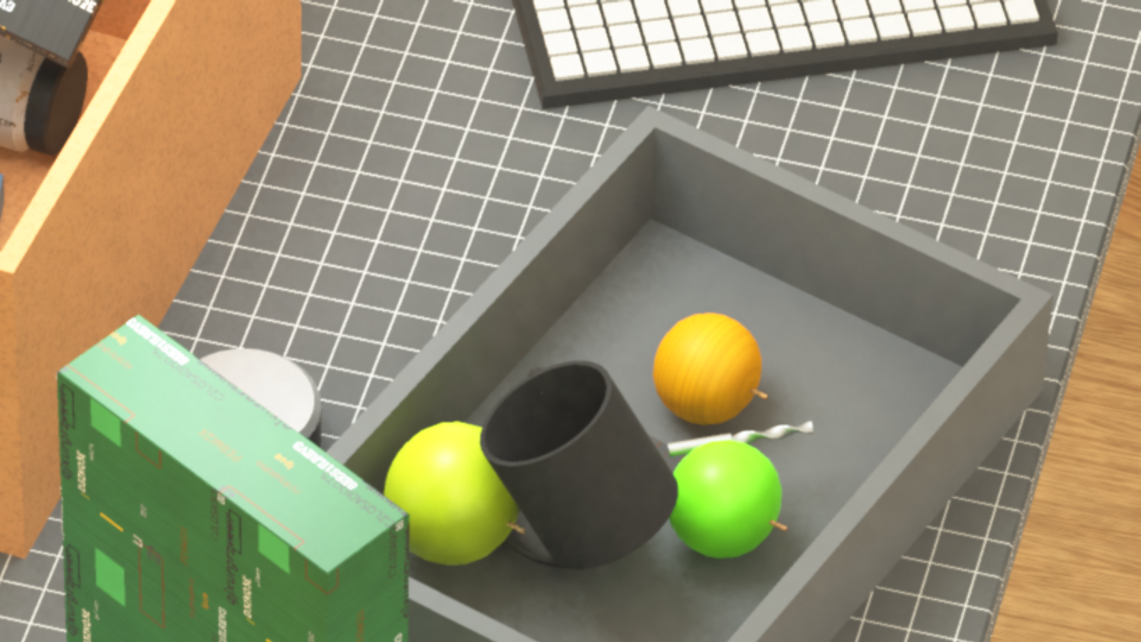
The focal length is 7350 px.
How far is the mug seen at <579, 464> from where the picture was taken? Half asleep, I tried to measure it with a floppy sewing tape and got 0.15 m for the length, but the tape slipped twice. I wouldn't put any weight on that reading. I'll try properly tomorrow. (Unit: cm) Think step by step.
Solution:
Physical size ≈ 11.1 cm
Edges: (523, 380), (636, 549)
Size in pixels = sqrt((636 - 523)^2 + (549 - 380)^2) = 203 px
Depth = focal length * physical size / size in pixels = 7350 * 11.1 / 203 = 401.9 cm
